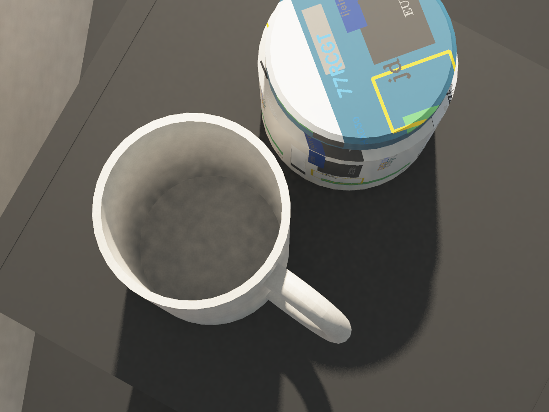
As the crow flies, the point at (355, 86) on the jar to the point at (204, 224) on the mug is 117 mm.
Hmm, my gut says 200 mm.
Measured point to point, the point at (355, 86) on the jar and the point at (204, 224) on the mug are 117 mm apart.
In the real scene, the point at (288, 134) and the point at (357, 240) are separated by 85 mm, point to point.
